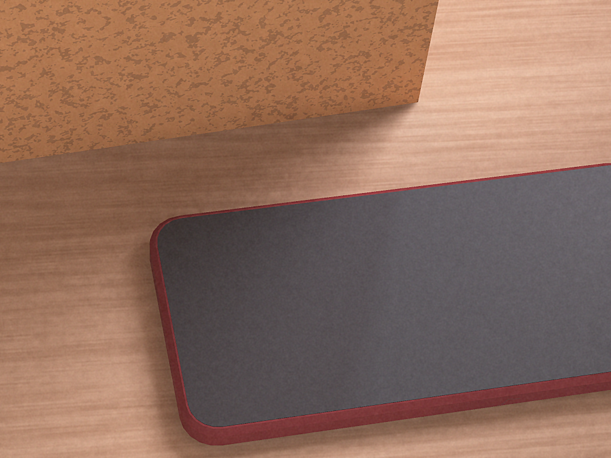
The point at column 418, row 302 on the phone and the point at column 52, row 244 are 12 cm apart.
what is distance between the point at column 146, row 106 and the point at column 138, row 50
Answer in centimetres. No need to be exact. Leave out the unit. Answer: 3
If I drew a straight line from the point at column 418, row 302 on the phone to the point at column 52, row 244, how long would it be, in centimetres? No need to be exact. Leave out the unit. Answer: 12
